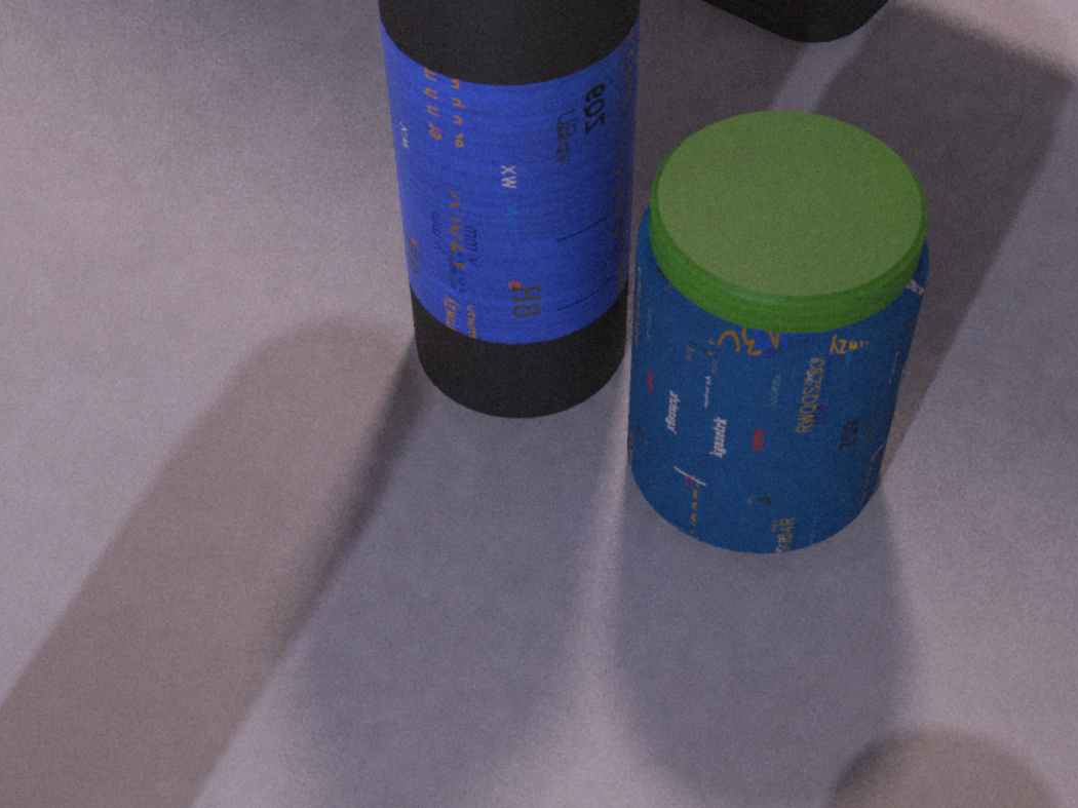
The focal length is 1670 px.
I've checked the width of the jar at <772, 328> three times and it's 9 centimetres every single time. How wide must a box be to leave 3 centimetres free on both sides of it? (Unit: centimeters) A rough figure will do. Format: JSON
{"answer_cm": 15}
